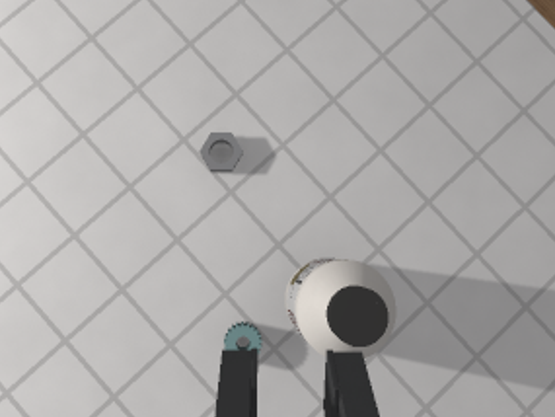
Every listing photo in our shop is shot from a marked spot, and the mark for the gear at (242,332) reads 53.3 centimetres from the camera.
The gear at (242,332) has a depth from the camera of 53.3 centimetres.
